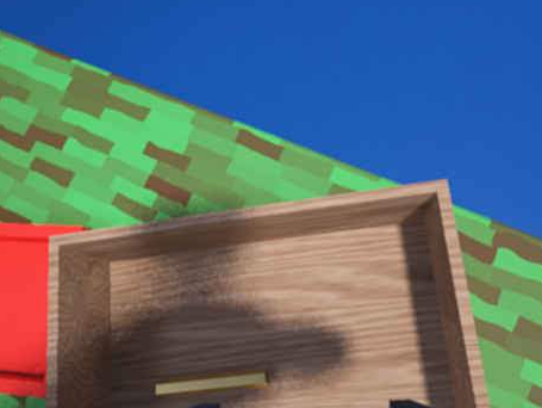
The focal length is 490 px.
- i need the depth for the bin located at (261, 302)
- About 10.5 inches
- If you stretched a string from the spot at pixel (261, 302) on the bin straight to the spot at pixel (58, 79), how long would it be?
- About 8.1 inches
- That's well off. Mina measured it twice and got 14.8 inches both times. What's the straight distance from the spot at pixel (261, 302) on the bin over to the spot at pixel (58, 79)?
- 14.8 inches
